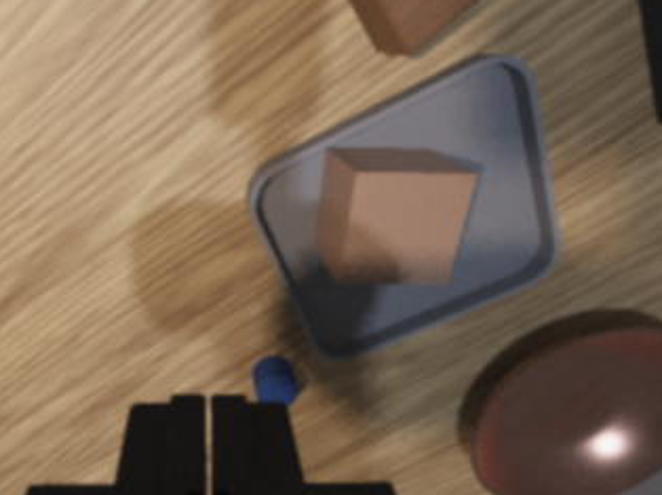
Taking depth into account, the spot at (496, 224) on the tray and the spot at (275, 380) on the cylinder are 14 centimetres apart.
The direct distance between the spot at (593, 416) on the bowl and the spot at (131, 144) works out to 33.3 centimetres.
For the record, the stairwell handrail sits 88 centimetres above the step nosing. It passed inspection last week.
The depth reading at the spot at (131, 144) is 24.1 centimetres.
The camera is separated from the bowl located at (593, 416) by 37.7 centimetres.
